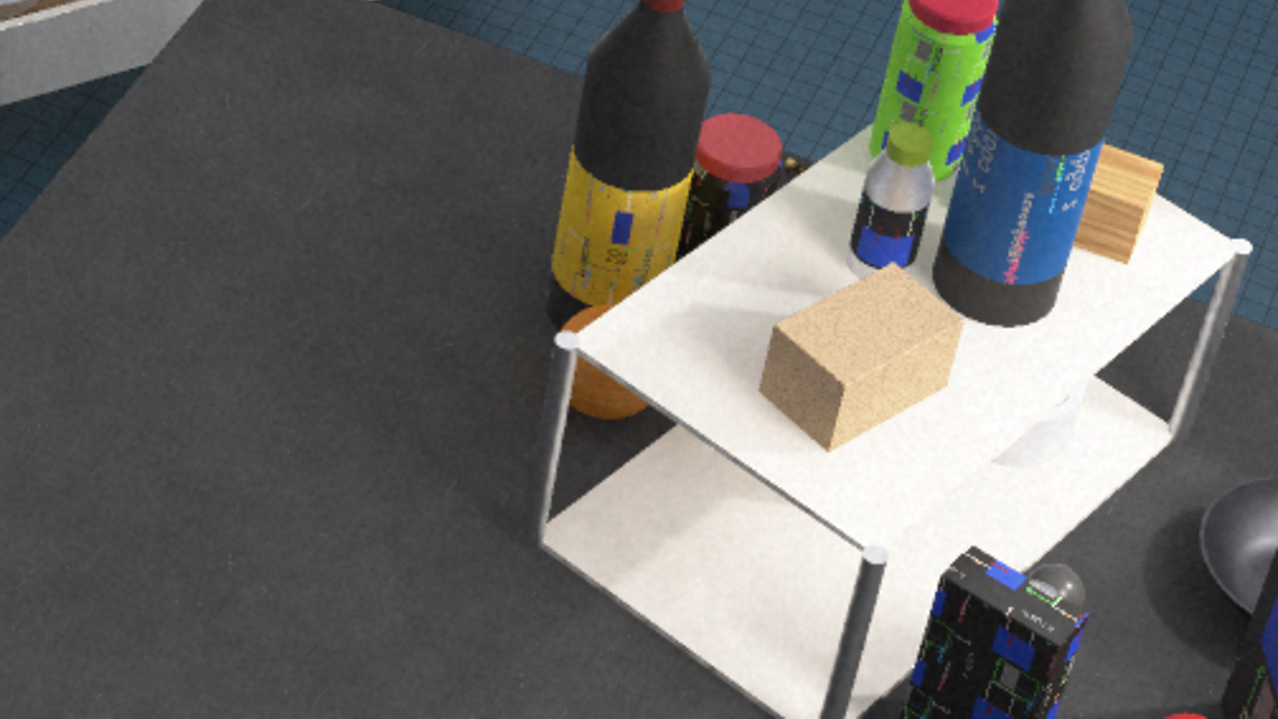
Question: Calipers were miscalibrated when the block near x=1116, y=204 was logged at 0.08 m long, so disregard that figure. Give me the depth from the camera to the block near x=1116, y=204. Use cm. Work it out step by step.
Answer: True span ≈ 7.1 cm
Edges: (1100, 253), (1132, 156)
Span in the image = √((1132 − 1100)² + (253 − 156)²) = 102 px
Focal length ≈ 3680 px
Distance = focal length × true span / span in the image = 3680 × 7.1 / 102 = 256.2 cm
